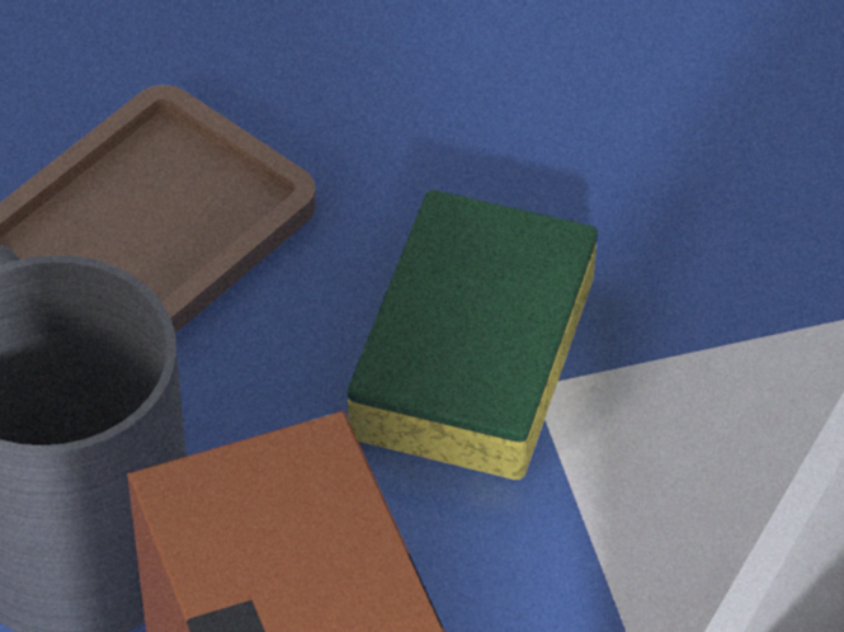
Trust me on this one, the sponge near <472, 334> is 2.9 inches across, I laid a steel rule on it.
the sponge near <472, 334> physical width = 2.9 inches.
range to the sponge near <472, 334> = 43.1 inches.
